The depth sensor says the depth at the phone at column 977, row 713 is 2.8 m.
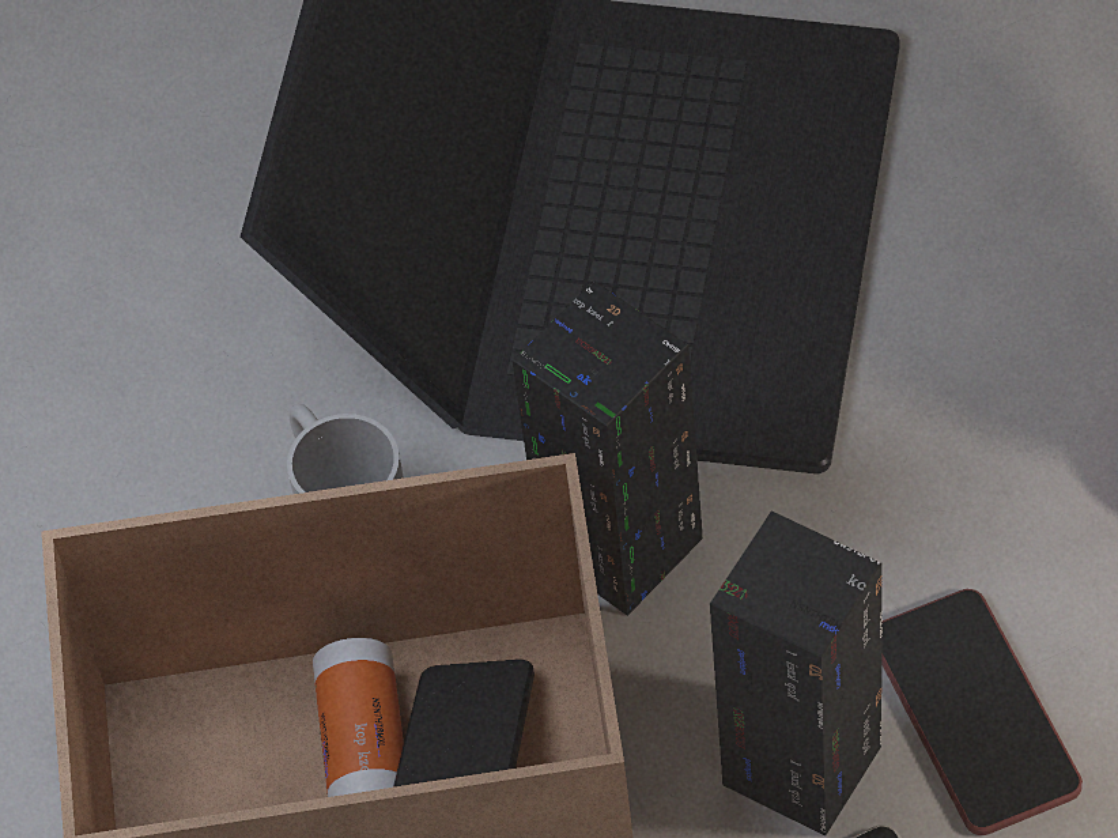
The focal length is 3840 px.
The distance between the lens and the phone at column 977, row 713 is 2.8 m.
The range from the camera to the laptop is 3.05 m.
